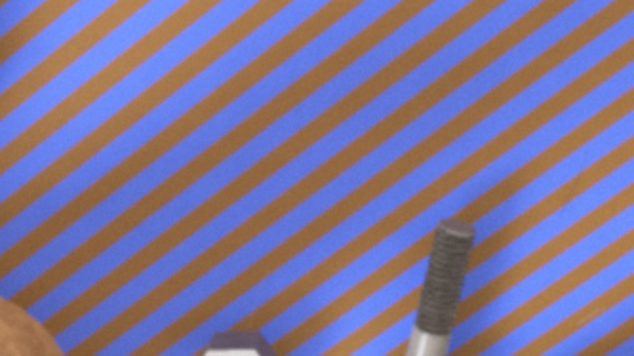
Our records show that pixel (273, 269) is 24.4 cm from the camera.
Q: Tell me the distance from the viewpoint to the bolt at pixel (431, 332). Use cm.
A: Around 23.1 cm.
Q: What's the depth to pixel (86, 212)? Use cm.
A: Around 24.3 cm.
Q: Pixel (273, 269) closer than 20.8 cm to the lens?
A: Nope.
